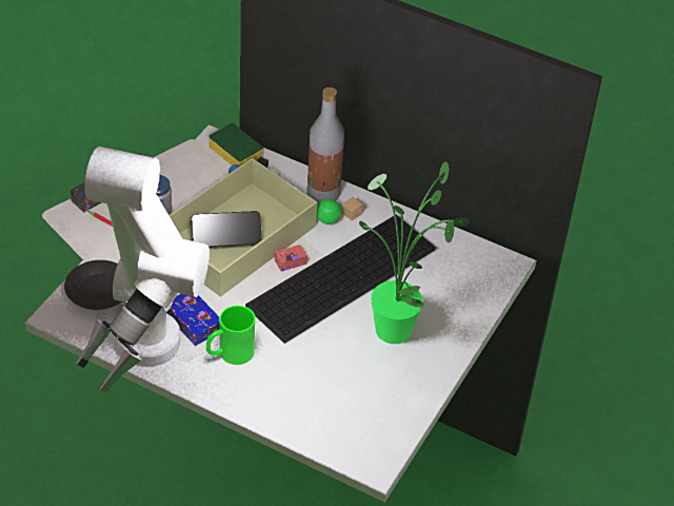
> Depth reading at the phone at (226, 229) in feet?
The scene depth at the phone at (226, 229) is 11.3 ft.
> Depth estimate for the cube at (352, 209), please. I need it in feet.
Along the camera's viewing axis, the cube at (352, 209) is 11.6 ft out.
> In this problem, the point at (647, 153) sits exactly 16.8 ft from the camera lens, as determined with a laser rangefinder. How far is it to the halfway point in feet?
That would be 8.4 ft.
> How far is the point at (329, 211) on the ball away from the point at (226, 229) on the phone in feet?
Taking depth into account, the point at (329, 211) on the ball and the point at (226, 229) on the phone are 0.8 ft apart.
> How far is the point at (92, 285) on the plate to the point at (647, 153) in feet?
Straight-line distance, the point at (92, 285) on the plate to the point at (647, 153): 7.7 ft.
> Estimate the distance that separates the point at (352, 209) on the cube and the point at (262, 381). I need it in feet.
The distance from the point at (352, 209) on the cube to the point at (262, 381) is 1.7 ft.
